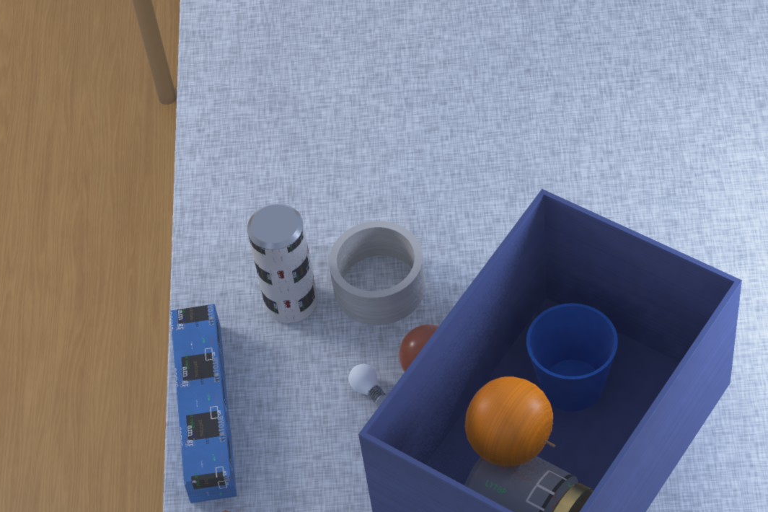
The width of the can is 5cm.
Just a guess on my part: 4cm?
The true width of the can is 5cm.
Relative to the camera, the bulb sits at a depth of 190cm.
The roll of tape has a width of 9cm.
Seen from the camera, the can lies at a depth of 189cm.
